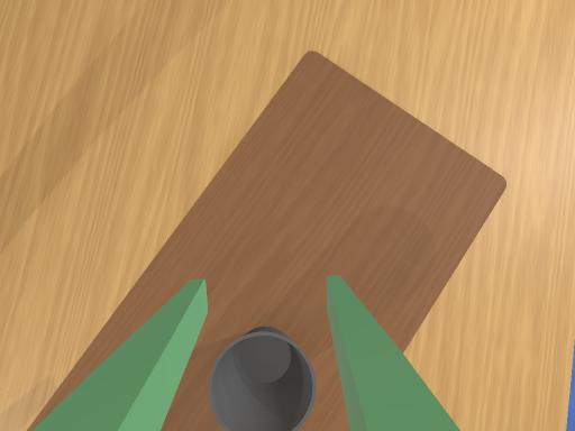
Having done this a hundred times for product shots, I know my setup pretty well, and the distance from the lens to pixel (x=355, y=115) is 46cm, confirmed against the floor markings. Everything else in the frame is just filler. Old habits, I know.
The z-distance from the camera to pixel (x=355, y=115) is 46cm.
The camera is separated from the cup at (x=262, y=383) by 41cm.
